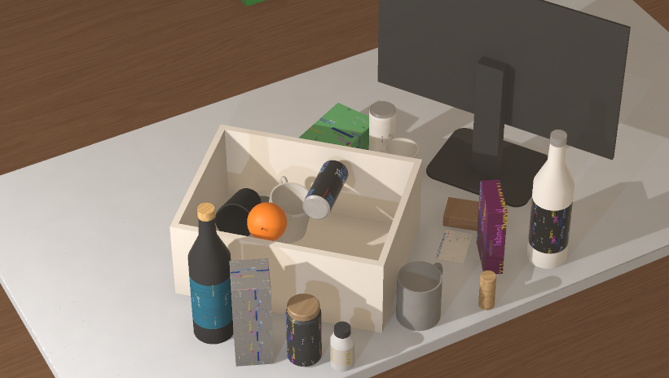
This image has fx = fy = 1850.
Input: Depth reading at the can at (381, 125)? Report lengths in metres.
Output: 3.66
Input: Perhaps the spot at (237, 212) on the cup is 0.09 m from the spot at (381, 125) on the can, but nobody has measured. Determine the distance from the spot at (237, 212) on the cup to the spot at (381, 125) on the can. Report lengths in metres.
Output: 0.35
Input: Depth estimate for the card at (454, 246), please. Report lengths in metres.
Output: 3.57
